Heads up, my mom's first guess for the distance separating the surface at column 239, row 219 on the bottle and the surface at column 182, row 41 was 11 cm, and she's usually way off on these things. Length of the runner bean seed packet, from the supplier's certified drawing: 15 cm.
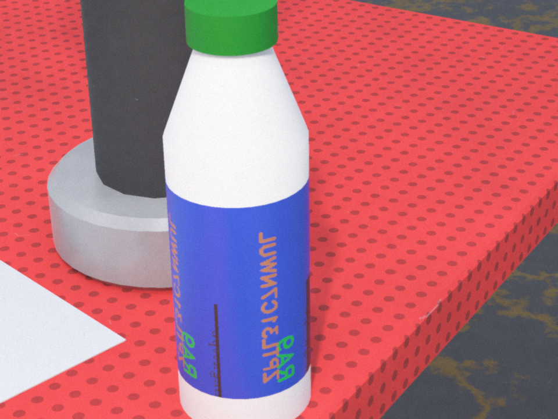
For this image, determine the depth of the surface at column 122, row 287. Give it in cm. Approximately 56.2 cm.
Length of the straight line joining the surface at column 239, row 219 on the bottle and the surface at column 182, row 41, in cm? Approximately 12.4 cm.
